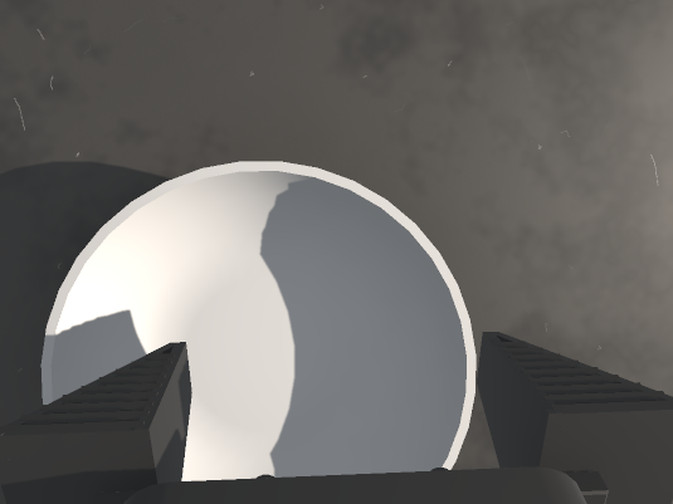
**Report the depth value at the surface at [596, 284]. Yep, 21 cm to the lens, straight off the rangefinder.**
21 cm

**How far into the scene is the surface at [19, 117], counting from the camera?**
approx. 19 cm

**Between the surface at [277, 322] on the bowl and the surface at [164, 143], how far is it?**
approx. 6 cm

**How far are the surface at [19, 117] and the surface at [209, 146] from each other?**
approx. 6 cm

